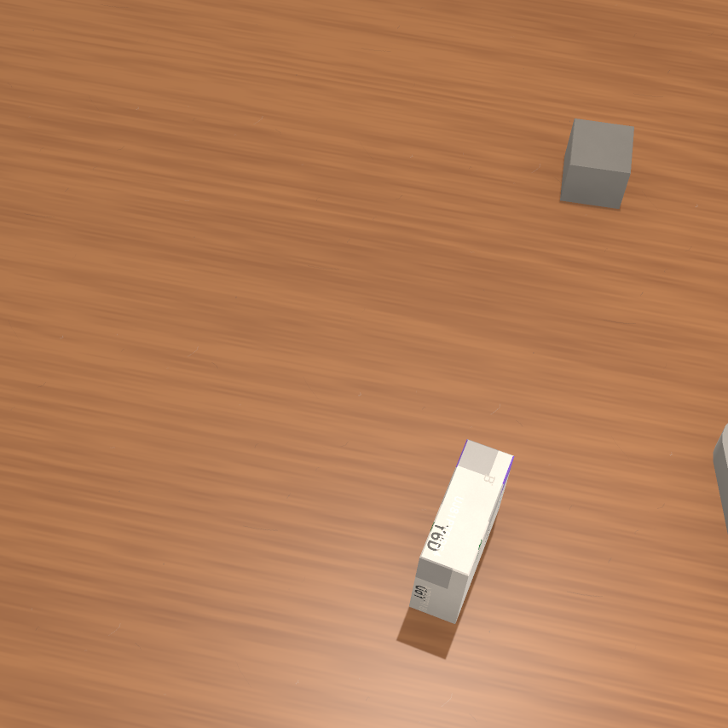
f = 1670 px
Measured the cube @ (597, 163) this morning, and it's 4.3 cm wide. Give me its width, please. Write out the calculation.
True size = 4.3 cm (your figure)
So the width is 4.3 cm.
